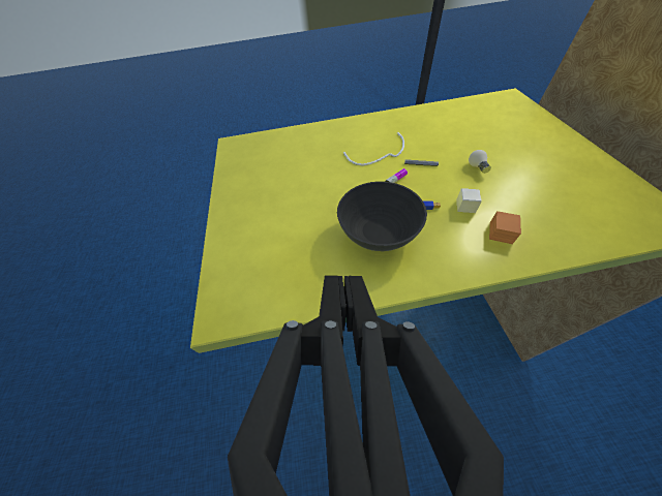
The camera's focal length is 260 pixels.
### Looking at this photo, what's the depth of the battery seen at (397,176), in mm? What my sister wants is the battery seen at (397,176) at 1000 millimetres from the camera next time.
About 518 millimetres.

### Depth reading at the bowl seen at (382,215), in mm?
About 470 millimetres.

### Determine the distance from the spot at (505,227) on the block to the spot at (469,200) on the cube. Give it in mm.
About 71 millimetres.

